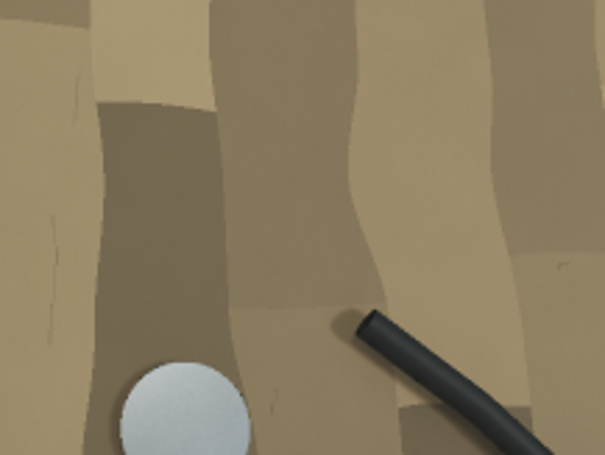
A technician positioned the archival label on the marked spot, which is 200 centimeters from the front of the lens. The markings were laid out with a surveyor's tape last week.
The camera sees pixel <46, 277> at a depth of 15.7 centimeters.
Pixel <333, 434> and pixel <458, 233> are 4.6 centimeters apart.
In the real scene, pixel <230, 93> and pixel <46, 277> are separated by 5.1 centimeters, point to point.
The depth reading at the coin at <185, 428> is 15.7 centimeters.
